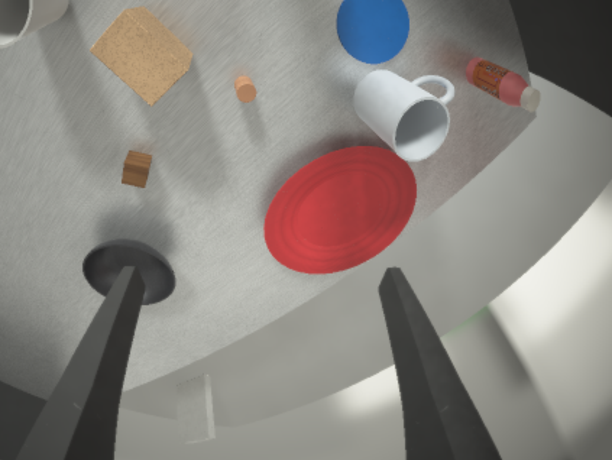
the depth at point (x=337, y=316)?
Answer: It's 2627 millimetres away.
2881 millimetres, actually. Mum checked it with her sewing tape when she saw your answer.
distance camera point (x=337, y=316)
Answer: Based on your figure, 2881 millimetres.
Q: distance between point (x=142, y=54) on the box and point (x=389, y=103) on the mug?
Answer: It comes to 263 millimetres.
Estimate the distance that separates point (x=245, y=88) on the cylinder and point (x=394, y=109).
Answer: Straight line: 167 millimetres.
